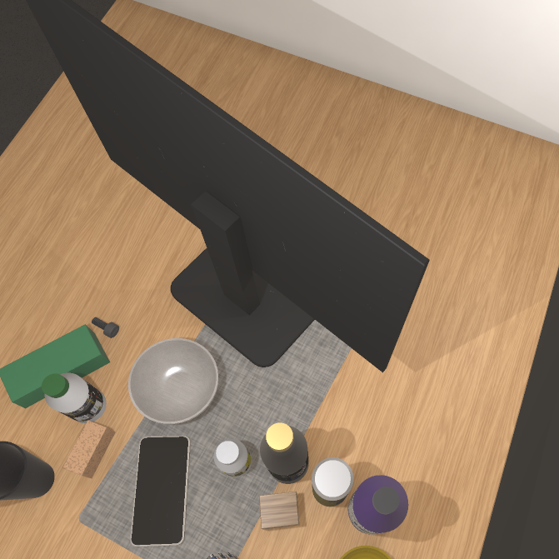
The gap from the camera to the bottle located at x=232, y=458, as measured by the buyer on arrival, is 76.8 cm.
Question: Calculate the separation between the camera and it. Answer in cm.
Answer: 76.8 cm

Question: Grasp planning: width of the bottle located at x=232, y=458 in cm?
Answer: 4.3 cm

